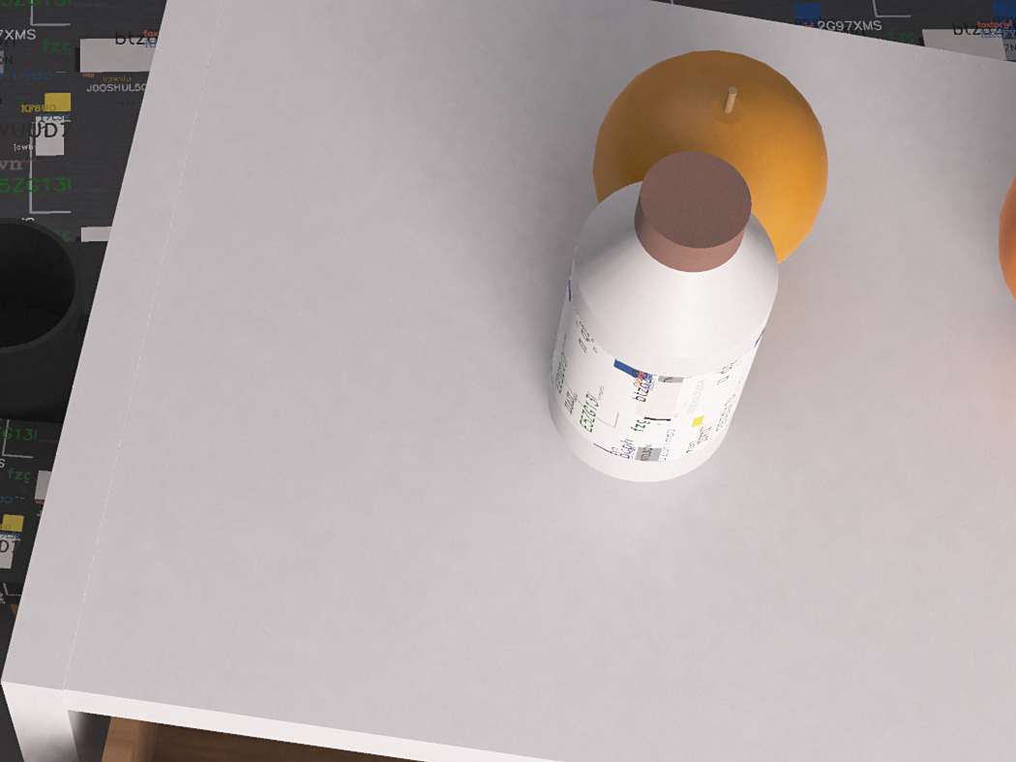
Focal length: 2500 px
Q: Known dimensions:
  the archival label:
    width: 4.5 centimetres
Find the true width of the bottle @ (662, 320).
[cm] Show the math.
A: Distance ≈ 69.5 cm
Edges: (568, 284), (757, 347)
Span in pixels = √((757 - 568)² + (347 - 284)²) = 199 px
Actual span = distance · span in pixels / focal length = 69.5 · 199 / 2500 = 5.5 cm
